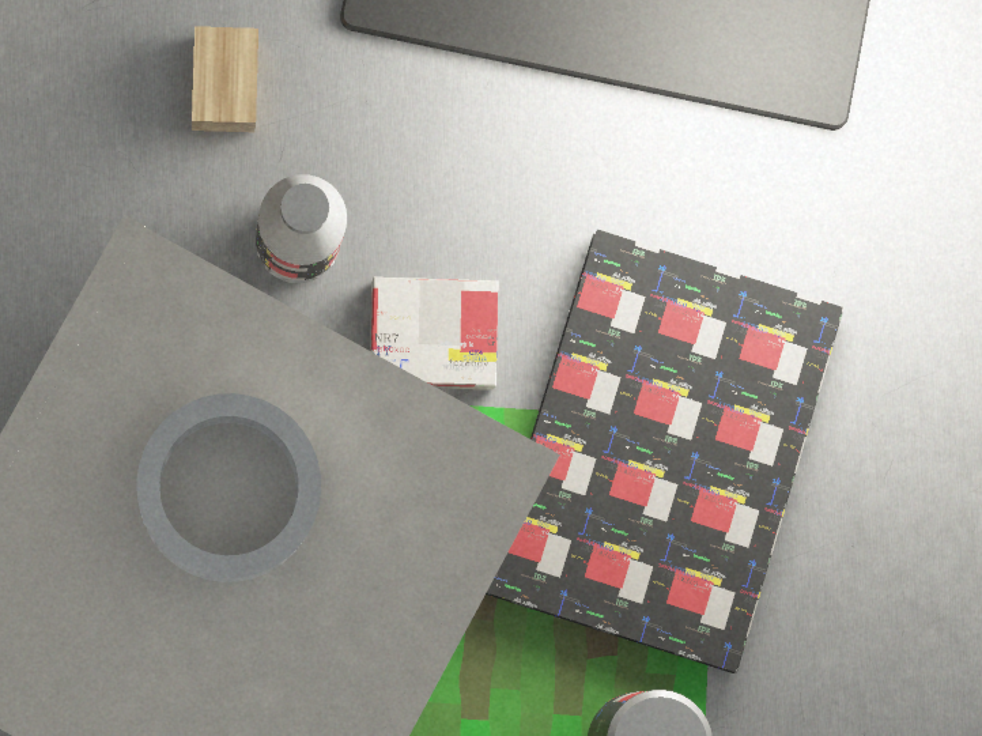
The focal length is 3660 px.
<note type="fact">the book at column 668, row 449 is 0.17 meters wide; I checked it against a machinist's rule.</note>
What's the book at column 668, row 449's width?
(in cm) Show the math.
Actual span = 17.0 cm (from the question)
There's nothing to calculate: the width is 17.0 cm.
